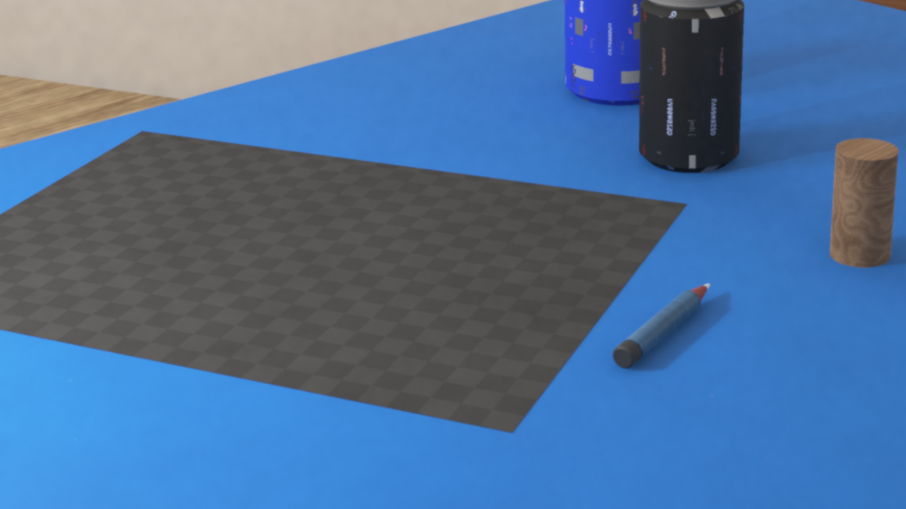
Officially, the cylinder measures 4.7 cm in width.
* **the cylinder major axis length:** 10.3 cm
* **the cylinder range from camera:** 126 cm
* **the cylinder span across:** 4.7 cm
